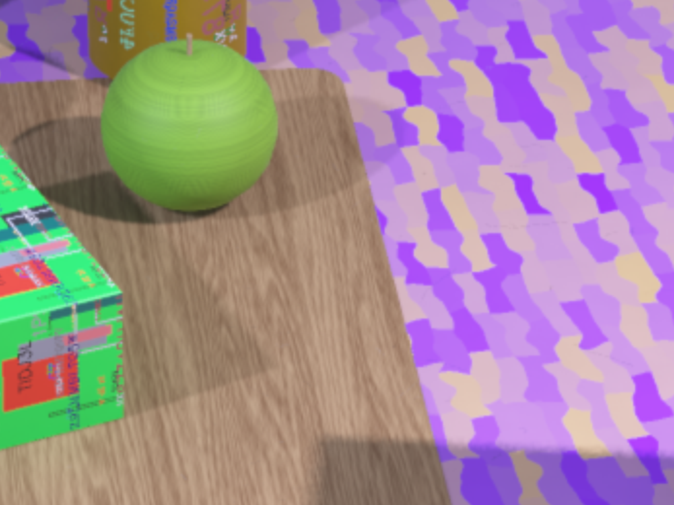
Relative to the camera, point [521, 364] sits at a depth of 2.1 metres.
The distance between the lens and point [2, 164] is 2.1 metres.
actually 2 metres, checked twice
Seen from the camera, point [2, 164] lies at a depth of 2 metres.
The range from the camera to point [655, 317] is 2 metres.
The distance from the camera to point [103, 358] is 1.9 metres.
